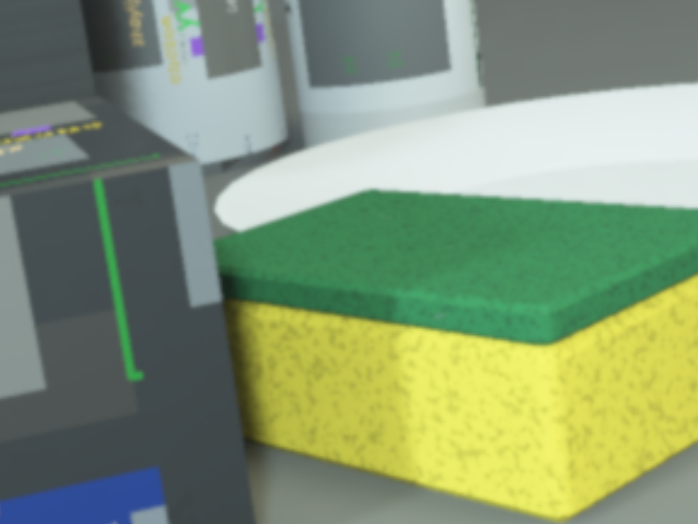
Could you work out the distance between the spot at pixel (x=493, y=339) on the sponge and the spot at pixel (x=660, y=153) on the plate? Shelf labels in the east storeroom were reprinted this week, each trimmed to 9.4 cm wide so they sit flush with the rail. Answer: 23.9 cm
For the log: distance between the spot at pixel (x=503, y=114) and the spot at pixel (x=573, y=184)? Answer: 6 cm
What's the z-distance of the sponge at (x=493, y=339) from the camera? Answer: 21.4 cm
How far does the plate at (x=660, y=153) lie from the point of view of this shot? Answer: 43.8 cm
